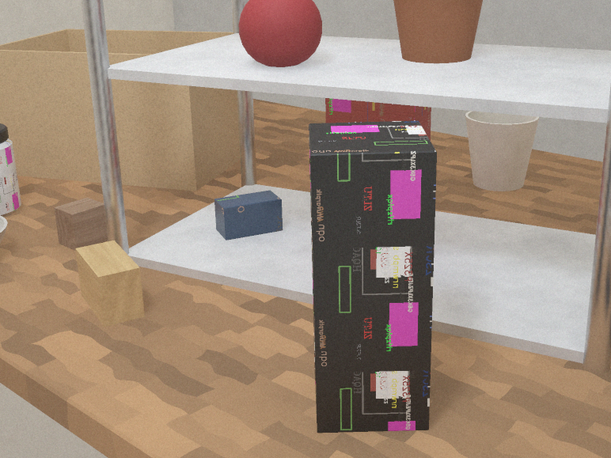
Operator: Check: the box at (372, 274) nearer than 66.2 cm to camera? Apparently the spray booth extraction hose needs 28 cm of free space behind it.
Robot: yes
